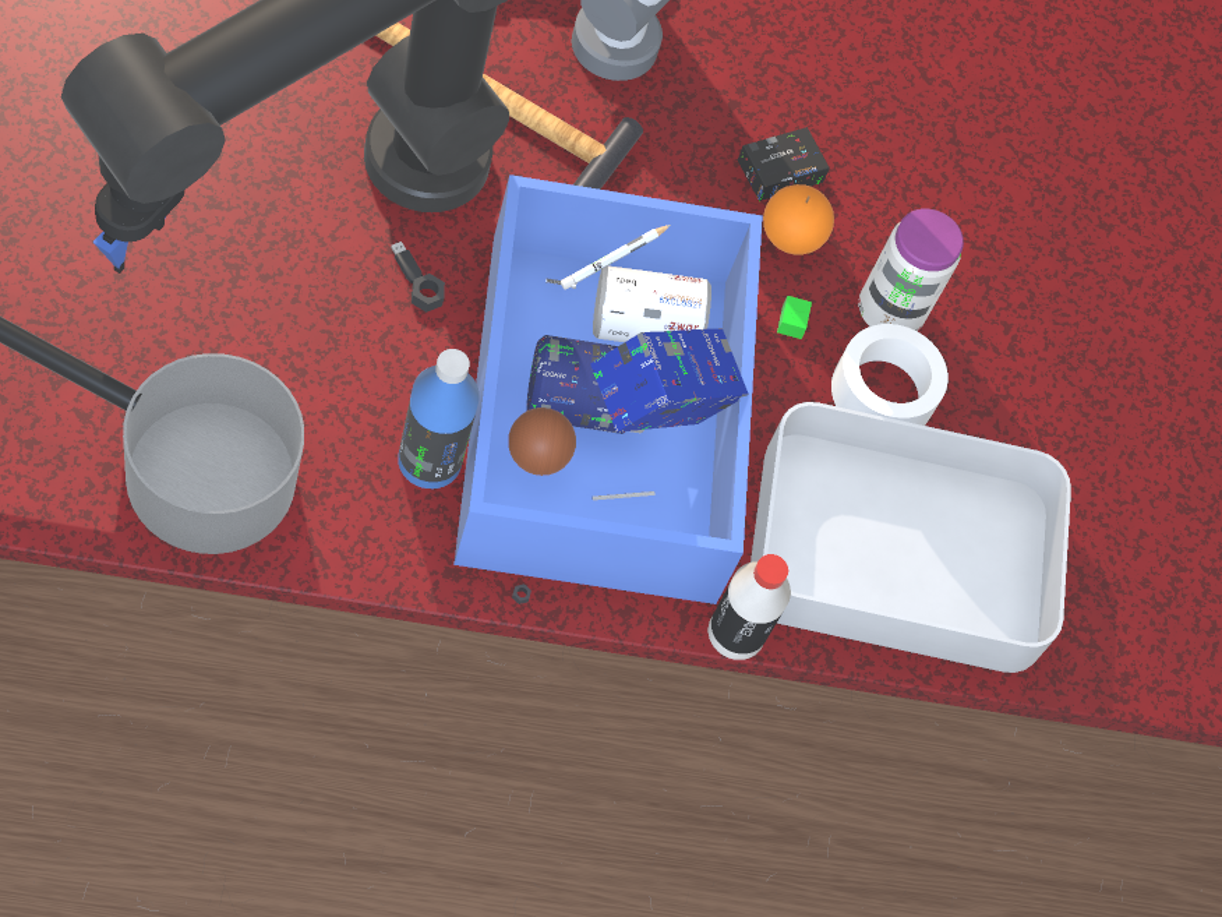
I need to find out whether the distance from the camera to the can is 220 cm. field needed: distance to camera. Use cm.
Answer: approx. 239 centimetres
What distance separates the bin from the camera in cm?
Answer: approx. 242 centimetres
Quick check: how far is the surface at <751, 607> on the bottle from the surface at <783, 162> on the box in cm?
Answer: approx. 57 centimetres
